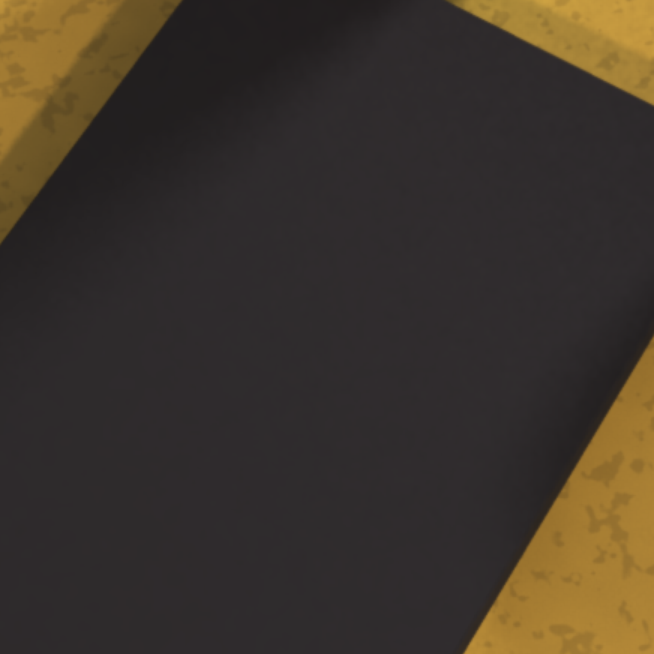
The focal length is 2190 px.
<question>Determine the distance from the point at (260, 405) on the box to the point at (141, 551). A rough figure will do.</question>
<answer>5 centimetres</answer>
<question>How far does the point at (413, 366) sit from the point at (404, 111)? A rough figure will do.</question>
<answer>8 centimetres</answer>
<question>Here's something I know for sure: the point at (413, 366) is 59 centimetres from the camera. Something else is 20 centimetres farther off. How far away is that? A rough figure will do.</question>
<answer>79 centimetres</answer>
